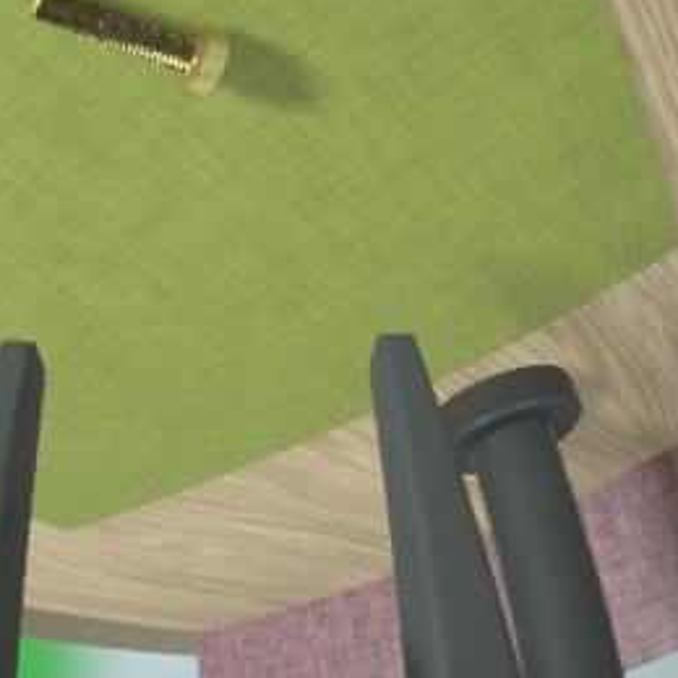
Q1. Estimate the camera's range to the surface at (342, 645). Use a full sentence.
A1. The camera sees the surface at (342, 645) at a depth of 28.1 inches.

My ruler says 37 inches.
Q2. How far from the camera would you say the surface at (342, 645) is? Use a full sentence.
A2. The distance between the lens and the surface at (342, 645) is 37 inches.

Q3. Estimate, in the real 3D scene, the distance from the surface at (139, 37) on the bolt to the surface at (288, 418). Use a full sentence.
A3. The vector from the surface at (139, 37) on the bolt to the surface at (288, 418) has a length of 12.3 inches.

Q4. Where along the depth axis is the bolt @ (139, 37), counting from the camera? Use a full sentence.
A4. The camera sees the bolt @ (139, 37) at a depth of 8.1 inches.

